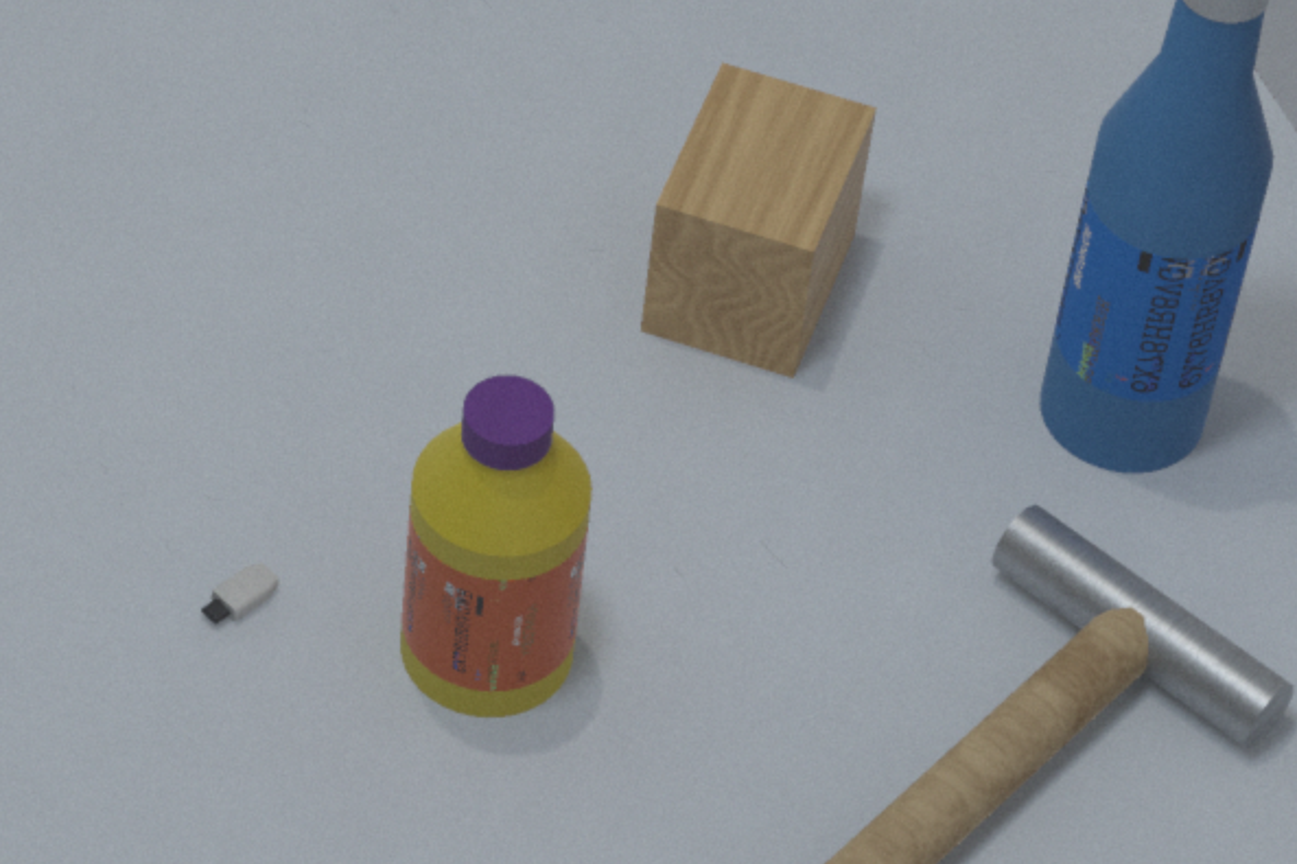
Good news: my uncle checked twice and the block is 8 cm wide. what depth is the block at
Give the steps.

True size = 8.0 cm (from the question)
Edges: (663, 190), (847, 247)
Apparent size = sqrt((847 - 663)**2 + (247 - 190)**2) = 193 px
Focal length ~ 4710 px
Depth = focal length * true size / apparent size = 4710 * 8.0 / 193 = 195.2 cm
